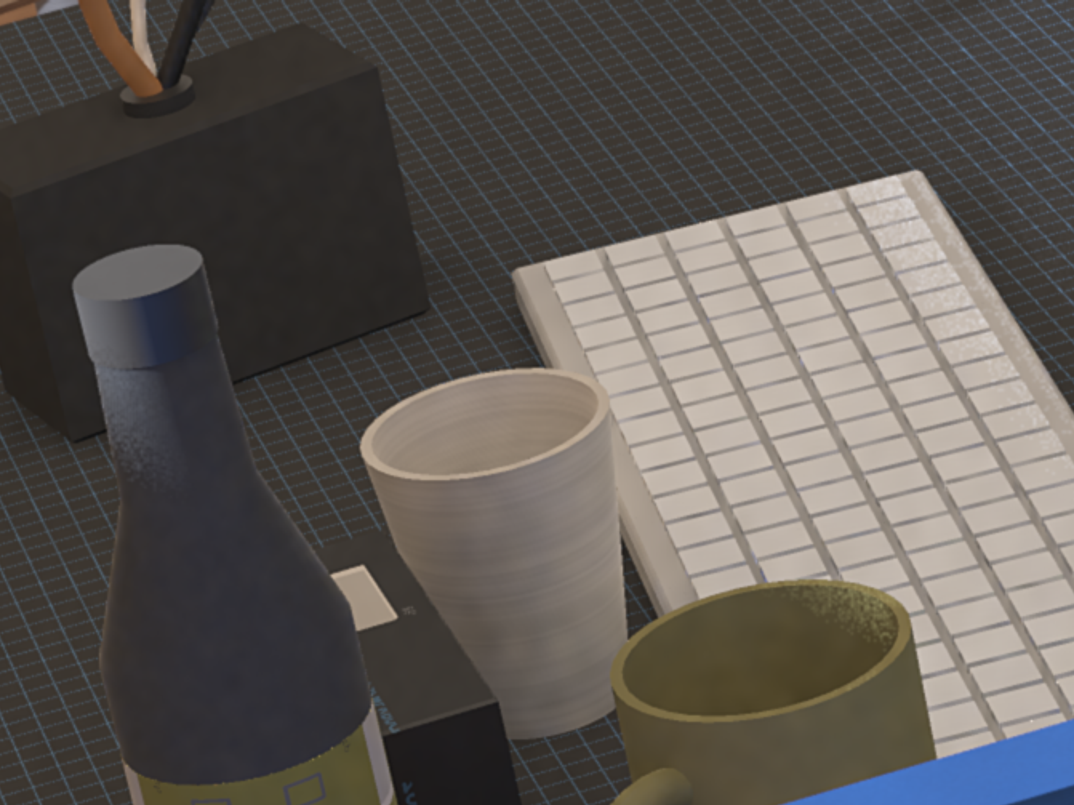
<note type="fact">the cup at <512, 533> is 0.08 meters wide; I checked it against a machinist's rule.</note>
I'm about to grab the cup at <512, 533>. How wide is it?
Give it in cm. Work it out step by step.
Real size = 8.0 cm (given)
There's nothing to calculate: the width is 8.0 cm.
